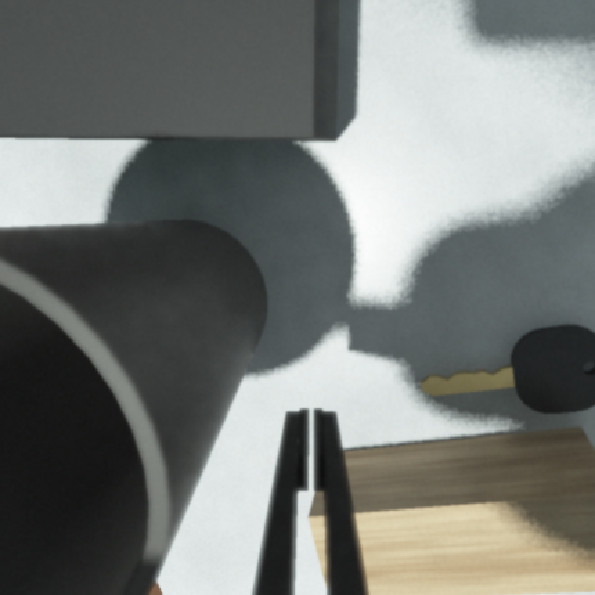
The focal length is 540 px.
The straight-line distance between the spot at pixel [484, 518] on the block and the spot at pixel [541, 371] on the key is 4.4 cm.
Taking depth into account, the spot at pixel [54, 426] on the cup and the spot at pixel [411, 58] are 13.3 cm apart.
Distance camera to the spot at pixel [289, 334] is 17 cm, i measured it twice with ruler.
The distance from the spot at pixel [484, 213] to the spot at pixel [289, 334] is 6.8 cm.
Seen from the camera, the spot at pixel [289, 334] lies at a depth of 17 cm.
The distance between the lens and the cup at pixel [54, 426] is 13.8 cm.
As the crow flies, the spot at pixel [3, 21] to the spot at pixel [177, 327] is 9.2 cm.
